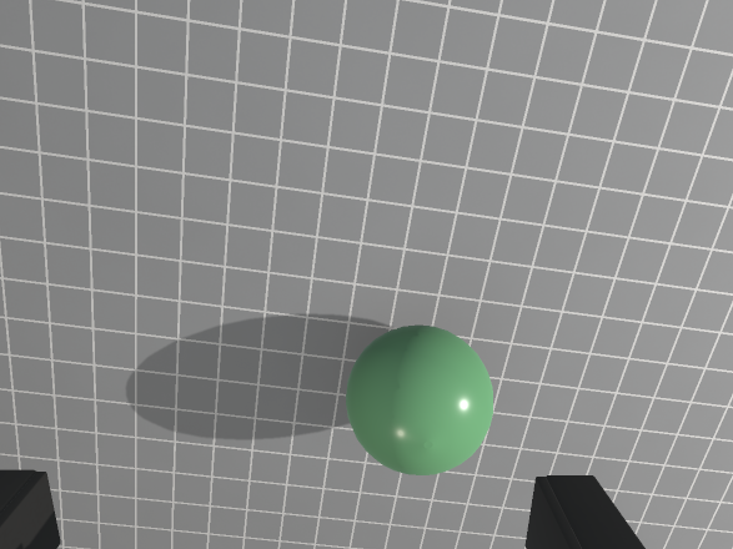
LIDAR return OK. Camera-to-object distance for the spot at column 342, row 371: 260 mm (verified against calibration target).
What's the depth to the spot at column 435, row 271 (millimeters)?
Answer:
That's 243 mm.
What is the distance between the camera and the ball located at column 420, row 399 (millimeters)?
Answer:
198 mm.
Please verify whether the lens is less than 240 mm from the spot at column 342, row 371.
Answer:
Nope.
